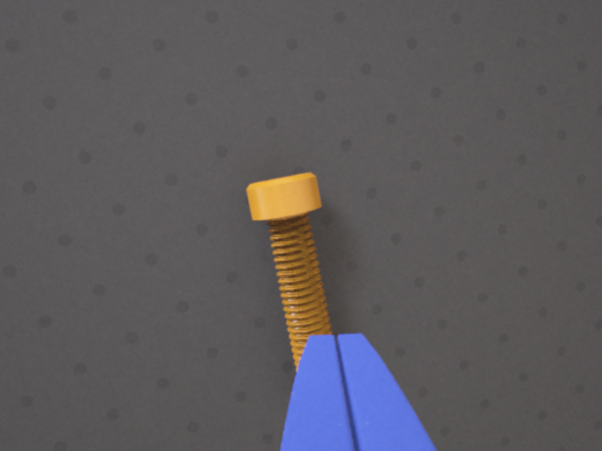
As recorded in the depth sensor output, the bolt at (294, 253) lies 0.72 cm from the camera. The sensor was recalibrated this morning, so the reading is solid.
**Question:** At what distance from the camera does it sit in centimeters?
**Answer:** I think there's been a mix-up: it looks like 20.3 cm, not 0.72 cm.

